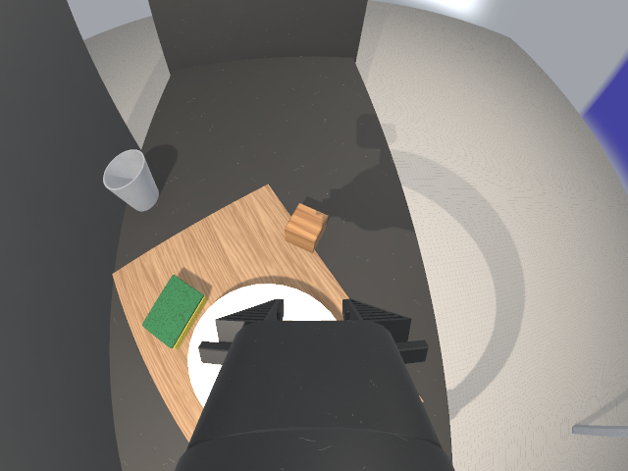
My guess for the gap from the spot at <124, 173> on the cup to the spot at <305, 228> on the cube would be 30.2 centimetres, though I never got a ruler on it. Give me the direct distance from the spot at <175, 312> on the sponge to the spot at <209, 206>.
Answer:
roughly 18.5 centimetres
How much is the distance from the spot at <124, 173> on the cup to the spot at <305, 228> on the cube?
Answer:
roughly 33.5 centimetres
